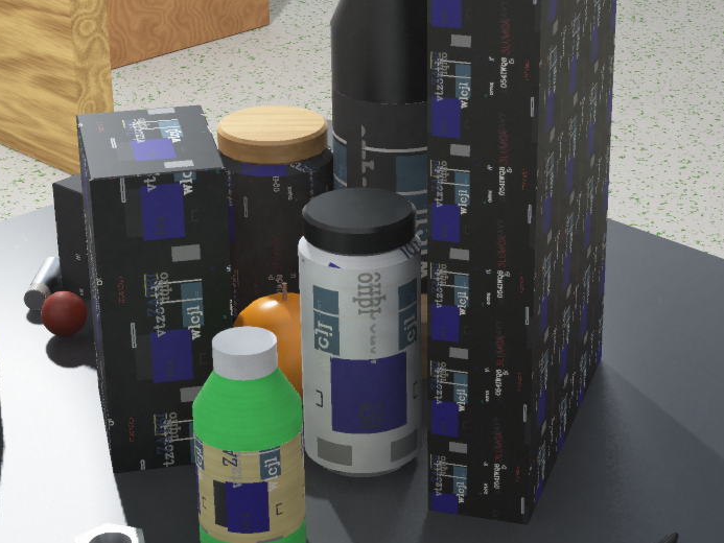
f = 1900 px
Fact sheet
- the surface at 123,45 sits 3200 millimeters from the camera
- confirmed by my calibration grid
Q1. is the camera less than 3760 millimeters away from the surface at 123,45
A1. Yes.

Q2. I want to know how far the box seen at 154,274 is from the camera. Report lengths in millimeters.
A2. 748 millimeters from the camera.

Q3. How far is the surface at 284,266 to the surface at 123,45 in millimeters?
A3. I get 2378 millimeters.

